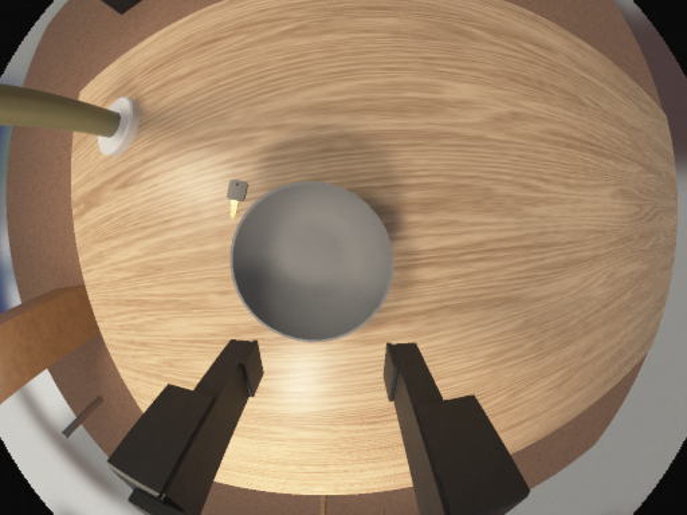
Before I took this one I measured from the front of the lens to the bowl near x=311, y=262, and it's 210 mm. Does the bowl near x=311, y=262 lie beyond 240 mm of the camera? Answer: nope
